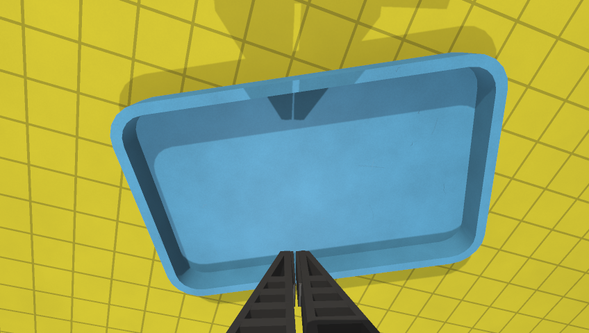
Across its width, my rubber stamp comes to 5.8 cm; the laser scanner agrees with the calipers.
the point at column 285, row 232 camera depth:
21.6 cm.
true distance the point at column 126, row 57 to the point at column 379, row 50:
14.7 cm.
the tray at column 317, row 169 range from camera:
19.6 cm.
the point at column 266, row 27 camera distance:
16.3 cm.
